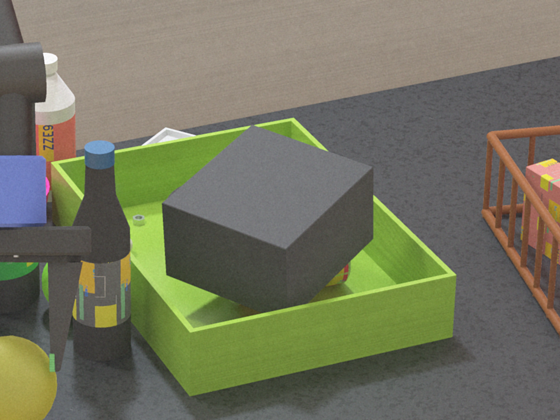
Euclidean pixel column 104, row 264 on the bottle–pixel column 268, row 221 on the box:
0.17 metres
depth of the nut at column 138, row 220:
2.83 metres
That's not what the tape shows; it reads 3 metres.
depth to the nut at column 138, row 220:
3 metres
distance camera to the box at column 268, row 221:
2.71 metres
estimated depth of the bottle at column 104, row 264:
2.68 metres
